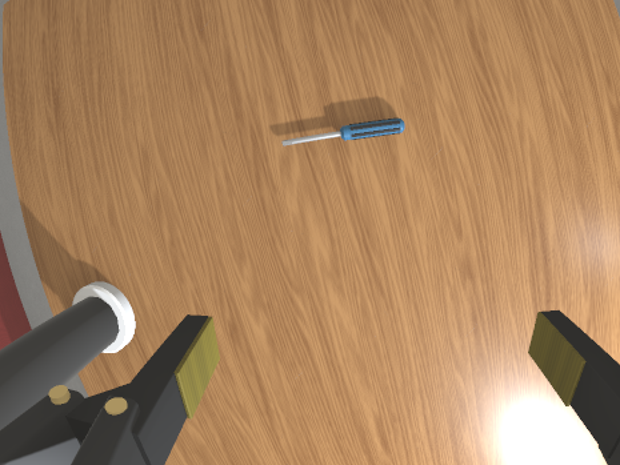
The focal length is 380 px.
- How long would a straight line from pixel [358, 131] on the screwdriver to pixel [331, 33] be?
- 113 millimeters.
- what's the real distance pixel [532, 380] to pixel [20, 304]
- 1791 millimeters.
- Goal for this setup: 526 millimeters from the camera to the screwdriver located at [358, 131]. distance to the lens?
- 364 millimeters.
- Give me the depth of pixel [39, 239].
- 428 millimeters.
